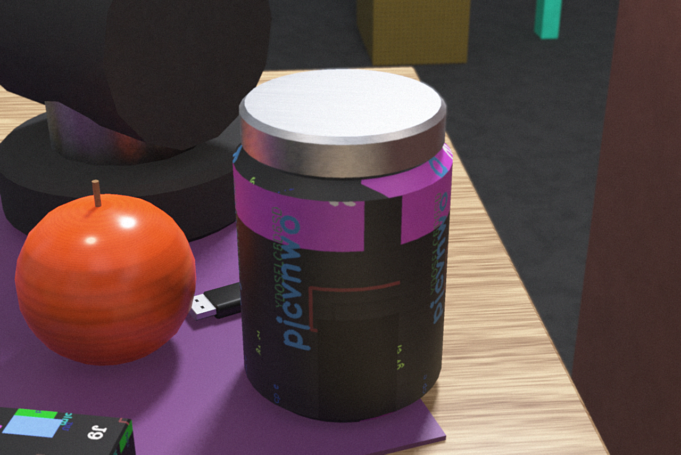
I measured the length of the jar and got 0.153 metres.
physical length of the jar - 0.153 metres
